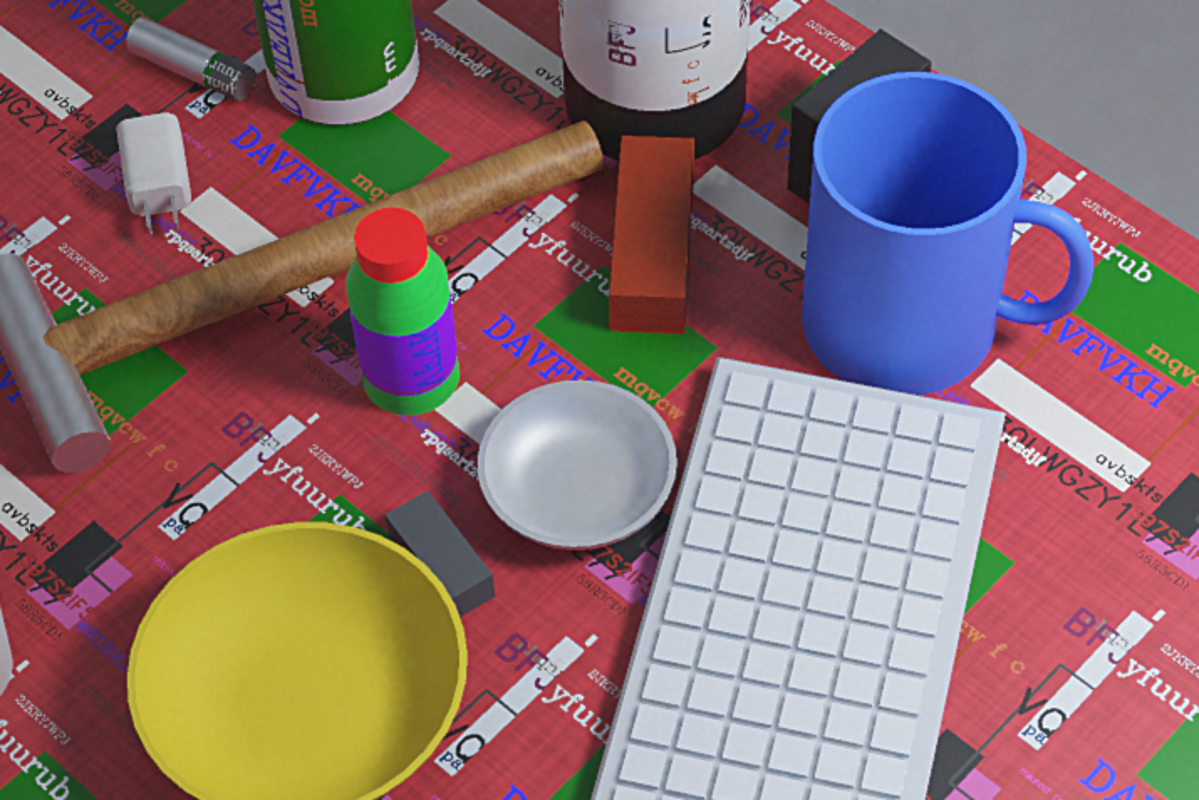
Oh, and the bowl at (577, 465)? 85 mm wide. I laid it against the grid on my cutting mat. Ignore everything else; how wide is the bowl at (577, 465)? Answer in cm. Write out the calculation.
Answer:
True size = 8.5 cm (given)
So the width is 8.5 cm.
